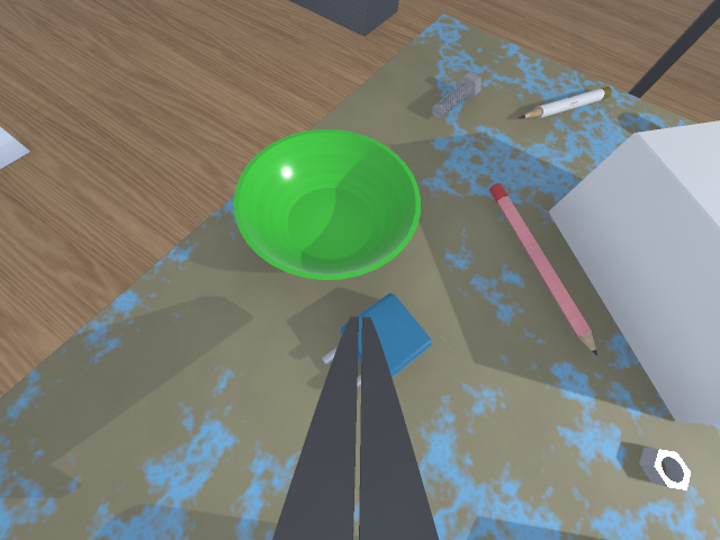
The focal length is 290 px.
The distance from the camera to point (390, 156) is 19 cm.
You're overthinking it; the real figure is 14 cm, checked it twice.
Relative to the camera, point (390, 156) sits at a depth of 14 cm.
